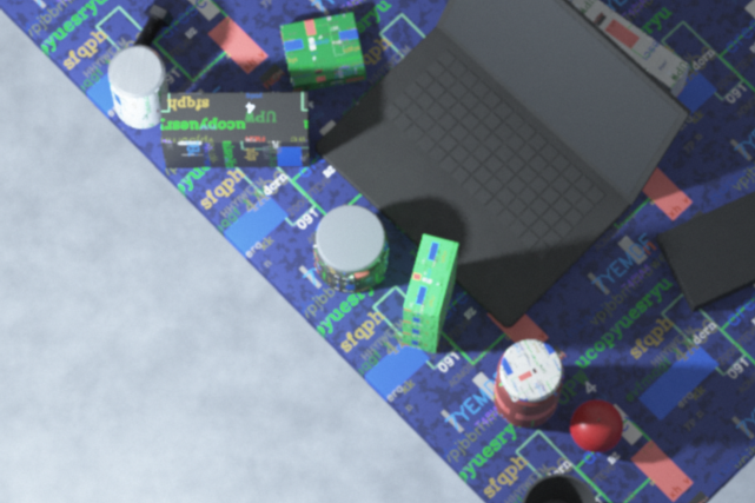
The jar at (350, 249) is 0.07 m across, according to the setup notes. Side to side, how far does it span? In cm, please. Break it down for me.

Actual size = 7.0 cm (from the question)
There's nothing to calculate: the width is 7.0 cm.
